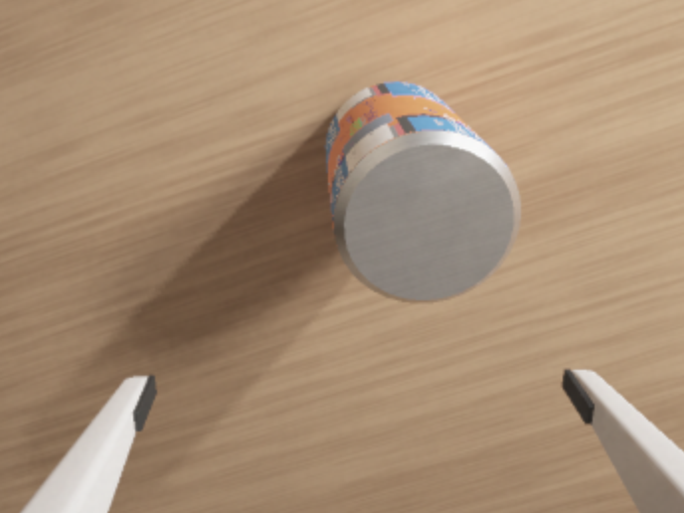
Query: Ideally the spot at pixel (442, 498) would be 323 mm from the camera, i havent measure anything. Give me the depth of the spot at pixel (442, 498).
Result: The depth is 450 mm.
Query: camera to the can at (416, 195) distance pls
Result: About 222 mm.
